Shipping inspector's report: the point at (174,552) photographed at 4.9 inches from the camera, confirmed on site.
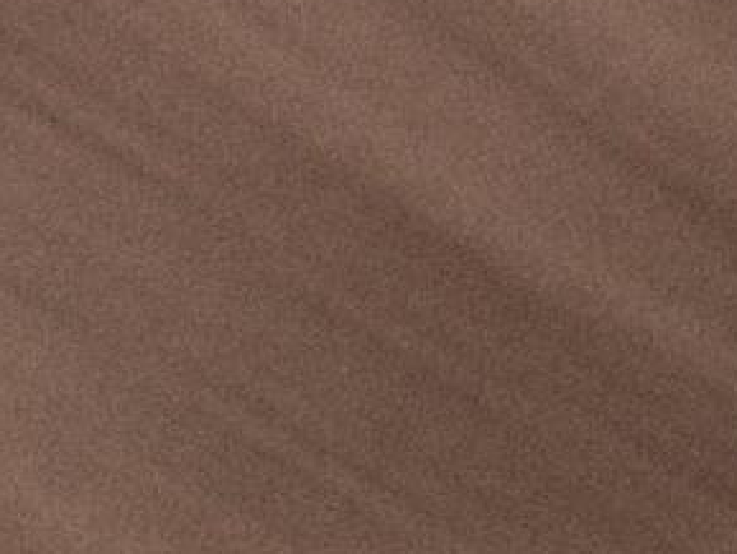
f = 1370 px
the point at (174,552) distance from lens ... 4.9 inches
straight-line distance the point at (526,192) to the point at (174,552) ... 1.8 inches
